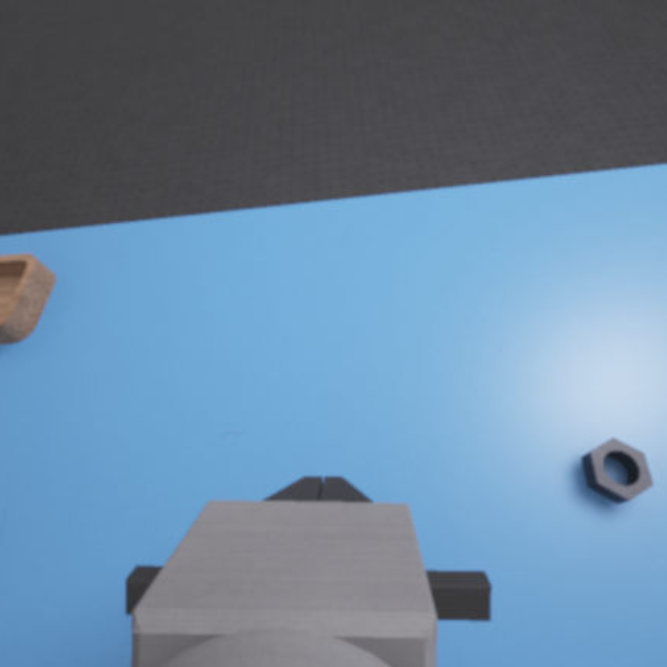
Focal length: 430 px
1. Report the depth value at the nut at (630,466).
About 0.215 m.
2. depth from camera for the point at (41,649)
Its depth is about 0.223 m.
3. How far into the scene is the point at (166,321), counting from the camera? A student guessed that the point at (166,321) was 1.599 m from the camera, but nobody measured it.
Depth: 0.302 m.
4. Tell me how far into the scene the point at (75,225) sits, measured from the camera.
1.41 m from the camera.
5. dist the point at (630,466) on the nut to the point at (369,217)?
approx 0.226 m
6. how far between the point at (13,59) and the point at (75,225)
About 1.322 m.
